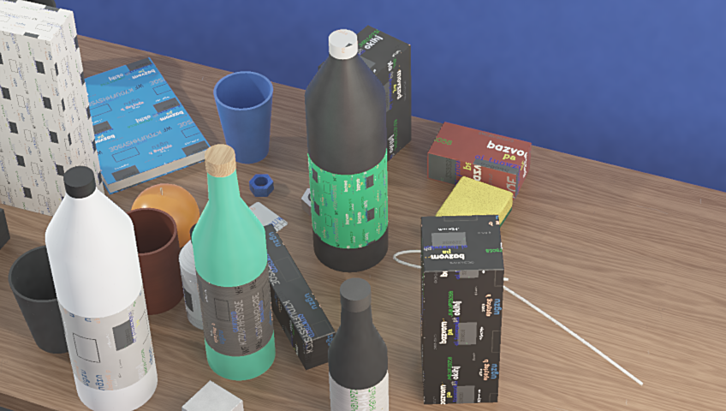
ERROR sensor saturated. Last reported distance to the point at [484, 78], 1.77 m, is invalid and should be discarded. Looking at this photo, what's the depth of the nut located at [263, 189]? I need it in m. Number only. 2.12
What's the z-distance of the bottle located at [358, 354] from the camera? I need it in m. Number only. 1.73
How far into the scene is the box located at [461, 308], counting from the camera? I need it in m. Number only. 1.78
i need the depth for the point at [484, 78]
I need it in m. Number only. 2.4
